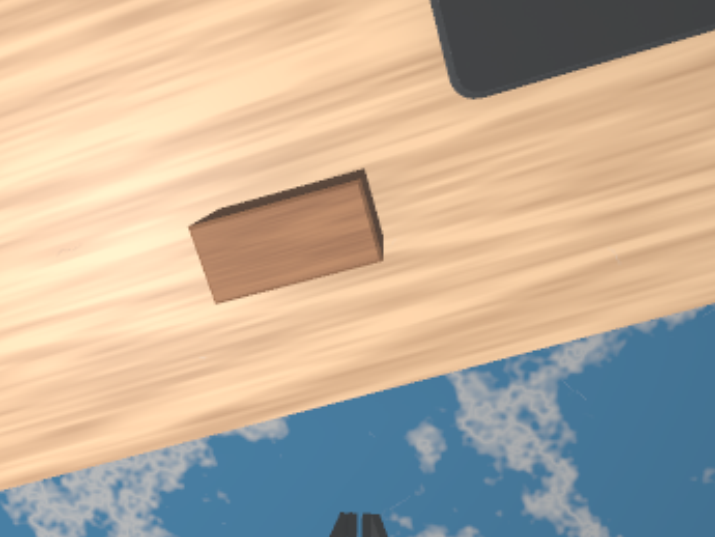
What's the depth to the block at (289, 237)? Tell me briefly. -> The block at (289, 237) has a depth from the camera of 17 cm.
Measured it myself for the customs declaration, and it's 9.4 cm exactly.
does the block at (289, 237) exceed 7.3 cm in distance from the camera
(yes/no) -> yes
